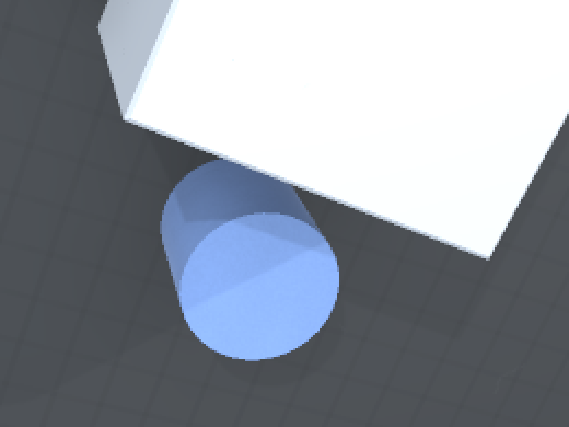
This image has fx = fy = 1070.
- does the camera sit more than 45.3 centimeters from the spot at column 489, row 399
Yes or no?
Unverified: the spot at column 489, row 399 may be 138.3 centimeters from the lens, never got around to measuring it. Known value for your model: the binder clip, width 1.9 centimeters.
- No
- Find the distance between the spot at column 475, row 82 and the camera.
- 18.6 centimeters
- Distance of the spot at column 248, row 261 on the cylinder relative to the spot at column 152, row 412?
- 7.2 centimeters
